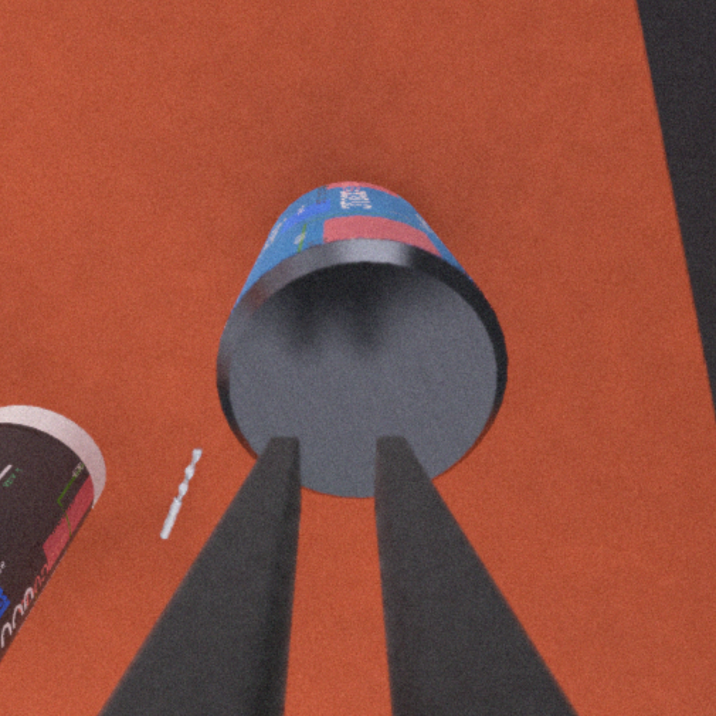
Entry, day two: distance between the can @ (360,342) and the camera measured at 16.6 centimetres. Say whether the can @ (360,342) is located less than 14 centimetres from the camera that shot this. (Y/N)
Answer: N
